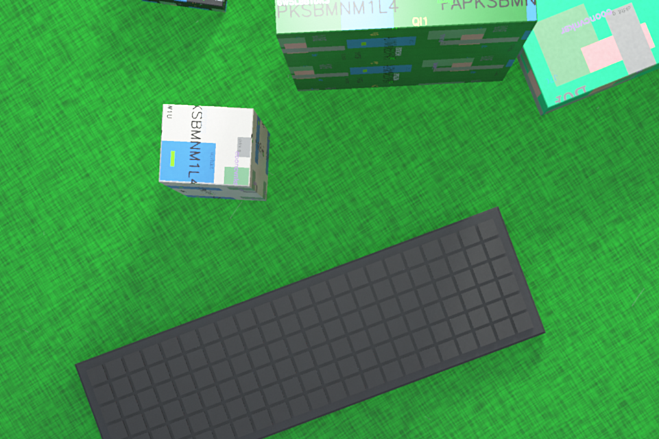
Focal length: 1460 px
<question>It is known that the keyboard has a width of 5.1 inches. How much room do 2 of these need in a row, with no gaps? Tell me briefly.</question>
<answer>That would be 10.2 inches.</answer>
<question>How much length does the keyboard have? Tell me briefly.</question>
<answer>It's 17.1 inches long.</answer>
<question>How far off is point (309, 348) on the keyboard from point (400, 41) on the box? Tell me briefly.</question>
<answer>I get 14.2 inches.</answer>
